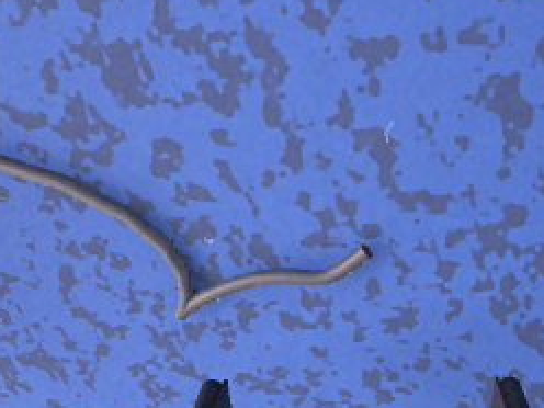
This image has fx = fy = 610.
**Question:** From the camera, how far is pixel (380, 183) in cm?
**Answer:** 17.1 centimetres.

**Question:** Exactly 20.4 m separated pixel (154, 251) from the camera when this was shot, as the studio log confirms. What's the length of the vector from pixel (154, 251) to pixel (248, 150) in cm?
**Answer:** 5 centimetres.

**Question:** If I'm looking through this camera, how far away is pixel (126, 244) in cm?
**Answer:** 20.7 centimetres.

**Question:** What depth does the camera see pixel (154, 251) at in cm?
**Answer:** It looks closer to 20.4 centimetres, so I'd double-check that 20.4 m.

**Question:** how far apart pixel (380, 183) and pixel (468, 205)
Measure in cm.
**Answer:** 2.5 centimetres.

